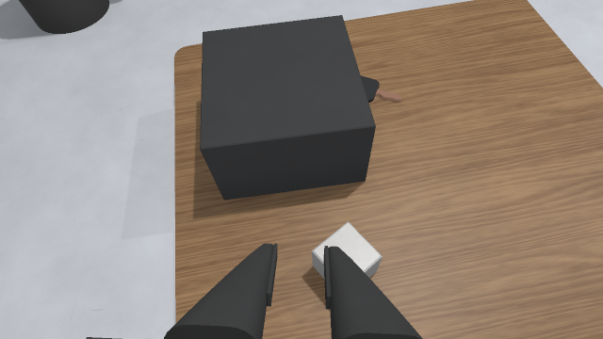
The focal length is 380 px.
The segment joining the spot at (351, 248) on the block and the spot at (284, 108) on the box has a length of 0.101 metres.
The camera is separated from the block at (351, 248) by 0.238 metres.
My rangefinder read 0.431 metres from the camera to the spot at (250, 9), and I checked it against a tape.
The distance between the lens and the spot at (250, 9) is 0.431 metres.
